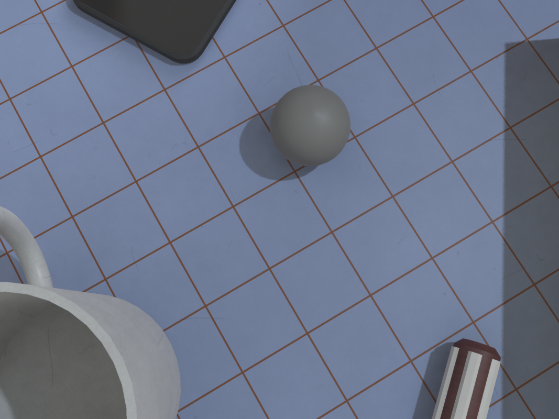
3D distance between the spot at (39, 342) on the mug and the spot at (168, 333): 60 mm
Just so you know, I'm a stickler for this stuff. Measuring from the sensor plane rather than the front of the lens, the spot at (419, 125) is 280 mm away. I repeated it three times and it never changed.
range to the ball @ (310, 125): 241 mm
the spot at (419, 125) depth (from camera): 280 mm
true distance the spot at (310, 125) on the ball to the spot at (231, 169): 51 mm
